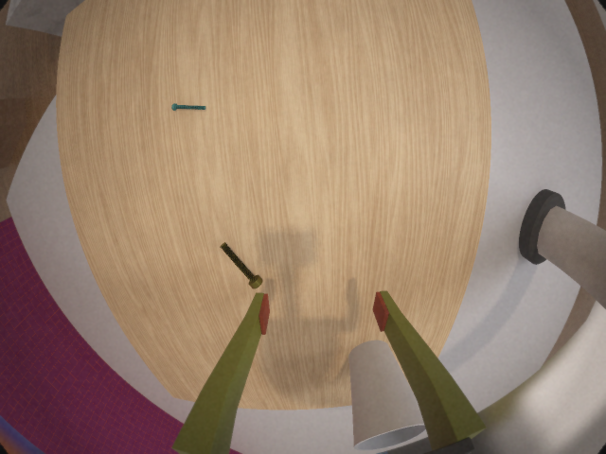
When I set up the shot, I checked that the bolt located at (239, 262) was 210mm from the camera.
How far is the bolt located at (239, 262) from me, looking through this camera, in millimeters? 210mm
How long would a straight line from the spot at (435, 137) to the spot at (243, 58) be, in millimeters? 182mm
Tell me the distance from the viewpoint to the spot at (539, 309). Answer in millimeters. 285mm
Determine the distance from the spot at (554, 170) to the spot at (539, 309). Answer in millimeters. 312mm
